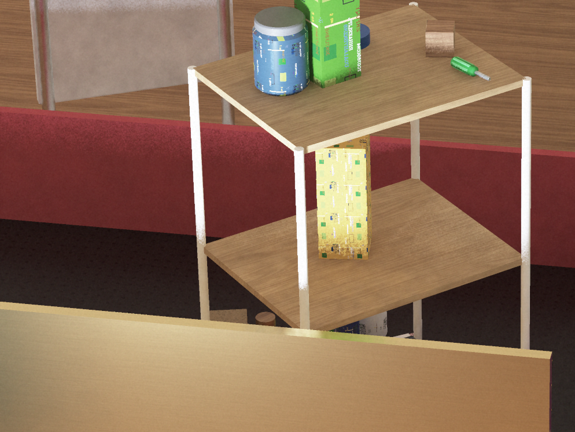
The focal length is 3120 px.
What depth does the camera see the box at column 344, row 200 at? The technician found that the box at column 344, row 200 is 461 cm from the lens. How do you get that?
Depth ≈ 461.0 cm, as given
No estimate is needed, so the answer is 461.0 cm.
